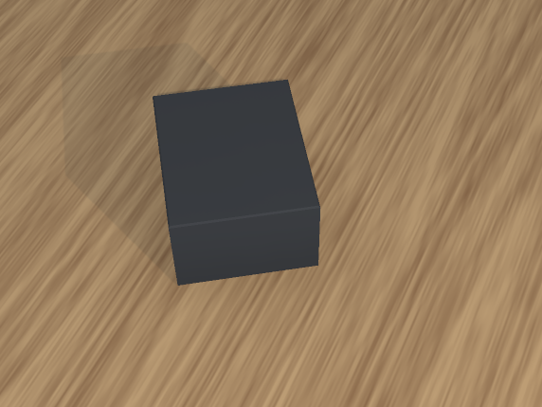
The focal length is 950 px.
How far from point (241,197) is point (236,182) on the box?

1 centimetre.

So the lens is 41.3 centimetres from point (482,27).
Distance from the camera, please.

41.3 centimetres.

